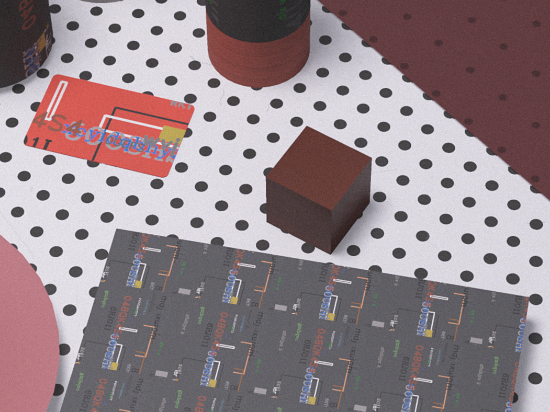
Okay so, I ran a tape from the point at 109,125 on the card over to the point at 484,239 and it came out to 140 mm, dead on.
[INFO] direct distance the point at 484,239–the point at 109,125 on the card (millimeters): 140
